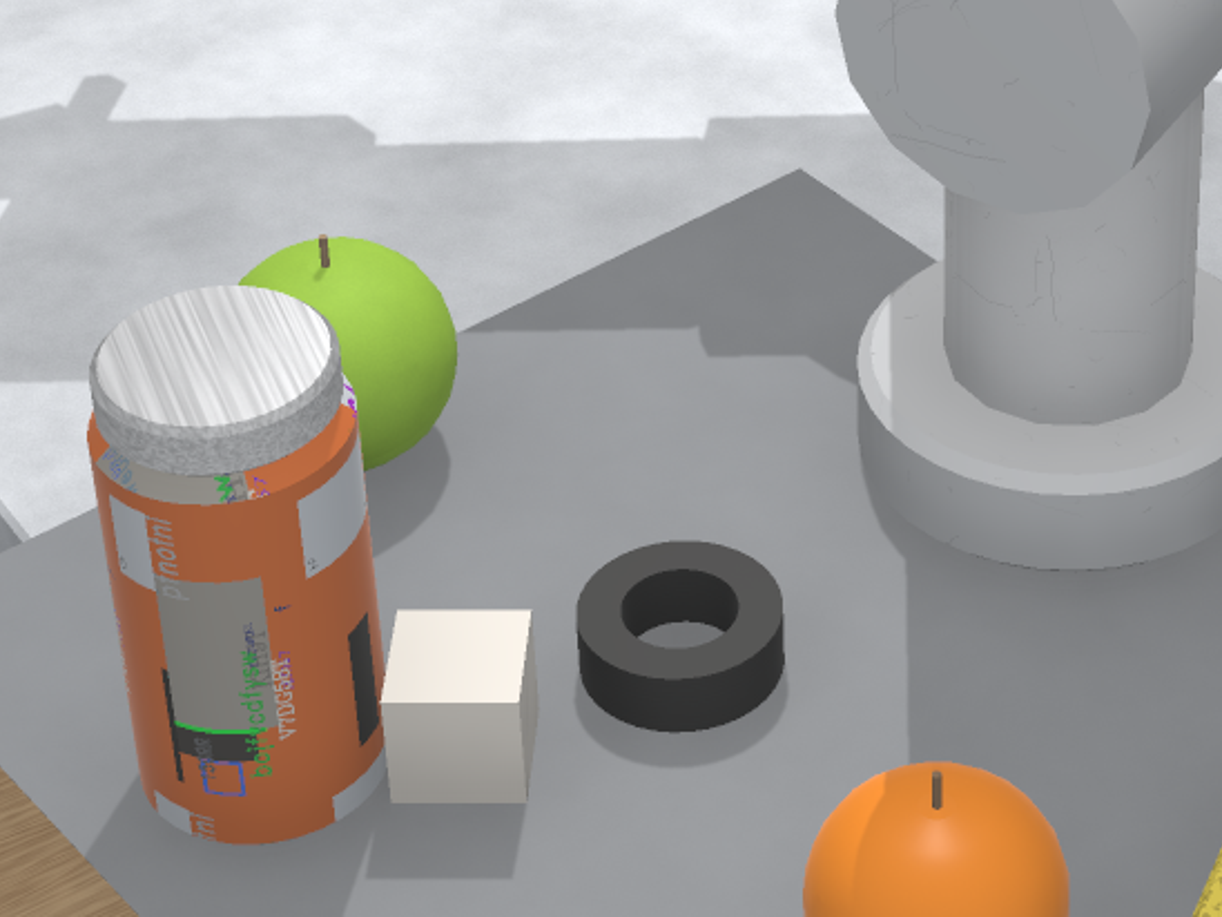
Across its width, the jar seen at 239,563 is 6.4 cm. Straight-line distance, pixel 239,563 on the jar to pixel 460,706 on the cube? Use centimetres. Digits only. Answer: 8.3
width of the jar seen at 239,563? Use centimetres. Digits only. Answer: 6.4
